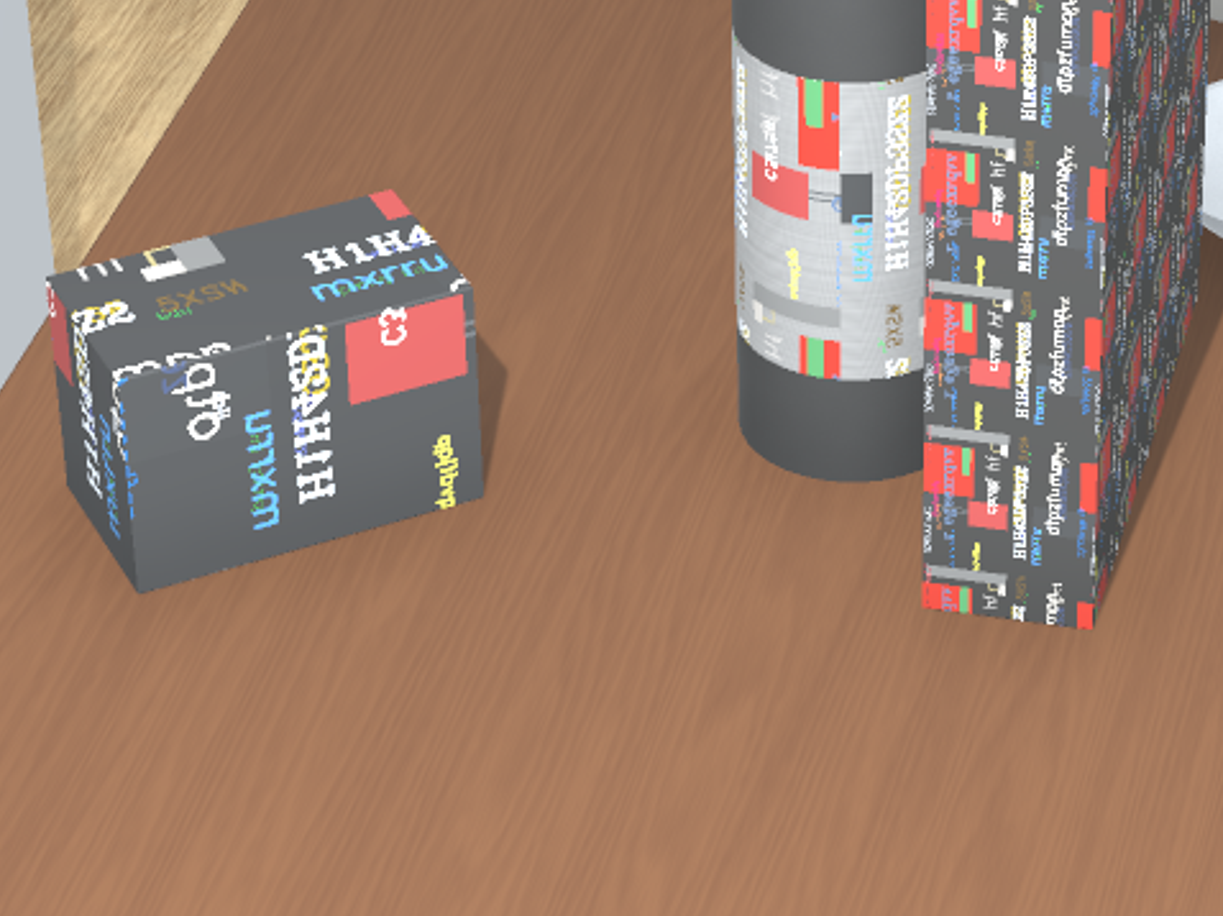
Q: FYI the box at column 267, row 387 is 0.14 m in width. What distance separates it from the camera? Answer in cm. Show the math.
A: Real span ≈ 14.0 cm (as stated)
Edge pixels: (64, 442), (474, 338)
Span in pixels = √((474 - 64)² + (442 - 338)²) = 423 px
Focal length ≈ 5120 px
Depth = focal length · real span / span in pixels = 5120 · 14.0 / 423 = 169.5 cm
